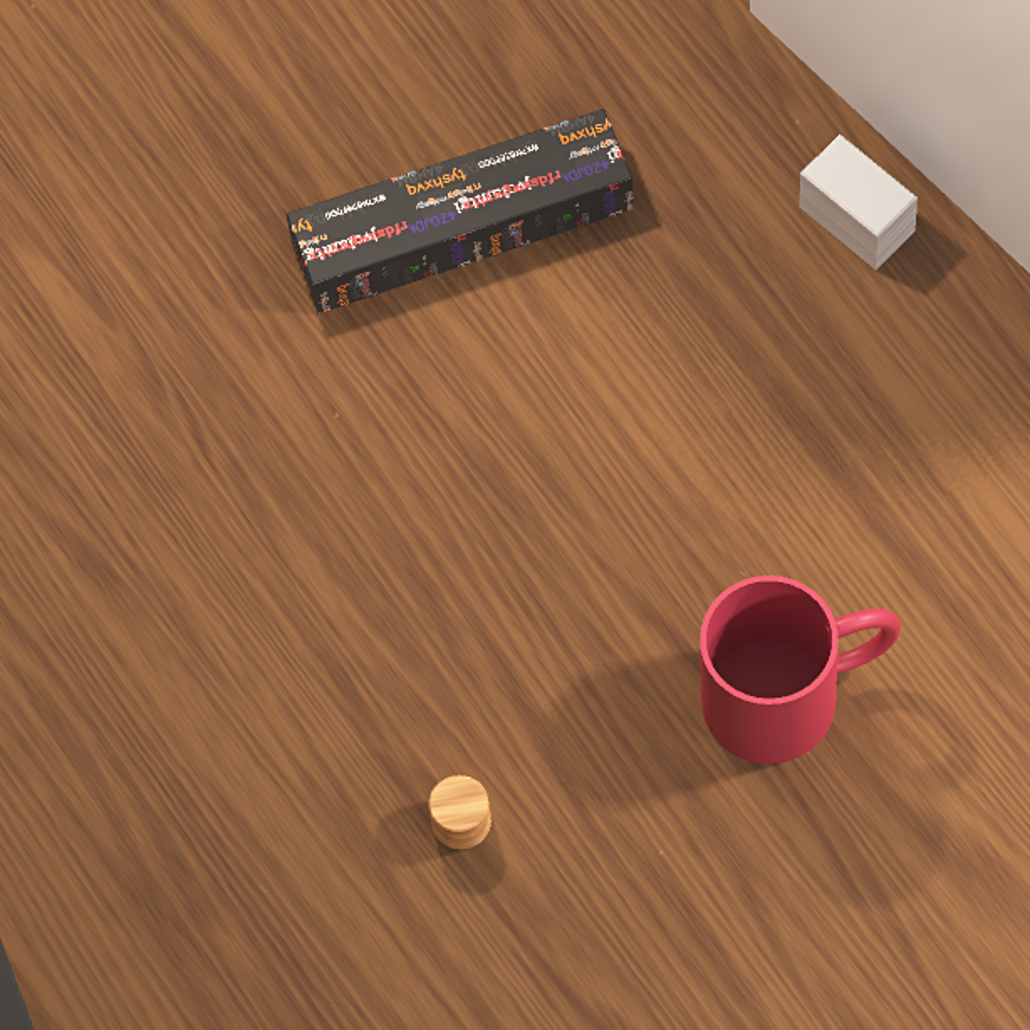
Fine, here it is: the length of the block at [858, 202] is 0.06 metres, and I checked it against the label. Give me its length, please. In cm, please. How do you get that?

Actual size = 6.0 cm (as stated)
There's nothing to calculate: the length is 6.0 cm.
